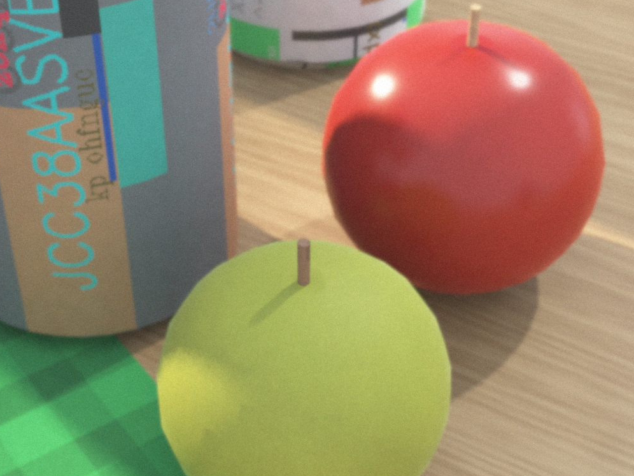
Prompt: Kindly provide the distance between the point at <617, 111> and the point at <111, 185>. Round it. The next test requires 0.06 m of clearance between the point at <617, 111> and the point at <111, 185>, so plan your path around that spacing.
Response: It's about 0.19 m.

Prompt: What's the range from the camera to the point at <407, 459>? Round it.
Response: About 0.24 m.

